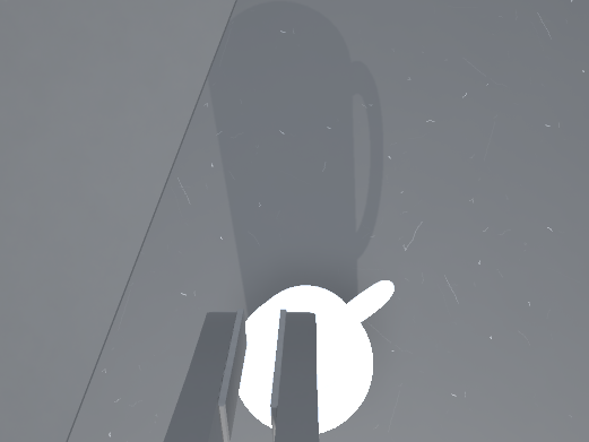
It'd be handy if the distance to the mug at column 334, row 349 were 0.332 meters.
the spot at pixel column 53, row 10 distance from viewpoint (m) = 1.127
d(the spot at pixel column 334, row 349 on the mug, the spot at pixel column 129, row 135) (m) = 0.8
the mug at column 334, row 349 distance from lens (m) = 0.449
